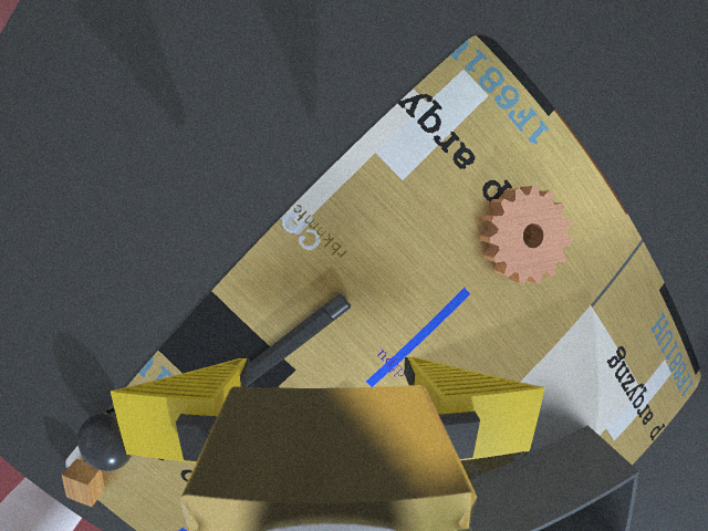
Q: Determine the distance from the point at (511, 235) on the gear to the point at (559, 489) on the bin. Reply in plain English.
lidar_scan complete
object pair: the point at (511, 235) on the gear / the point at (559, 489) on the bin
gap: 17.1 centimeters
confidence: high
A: According to the information above, 17.1 centimeters.
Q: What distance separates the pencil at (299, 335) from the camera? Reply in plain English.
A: 21.9 centimeters from the camera.
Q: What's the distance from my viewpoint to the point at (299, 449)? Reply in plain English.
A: 7.2 centimeters from the camera.
